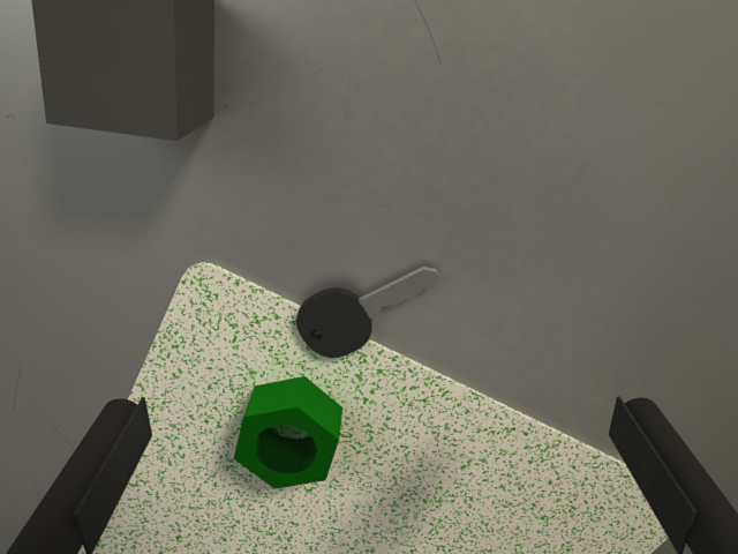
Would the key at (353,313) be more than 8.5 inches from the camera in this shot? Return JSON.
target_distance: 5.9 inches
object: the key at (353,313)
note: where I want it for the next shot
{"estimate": false}
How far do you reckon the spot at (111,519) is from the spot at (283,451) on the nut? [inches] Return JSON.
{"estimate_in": 3.4}
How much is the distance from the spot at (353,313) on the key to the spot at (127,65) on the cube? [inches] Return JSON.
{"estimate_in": 3.7}
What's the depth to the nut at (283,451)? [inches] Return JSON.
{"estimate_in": 7.9}
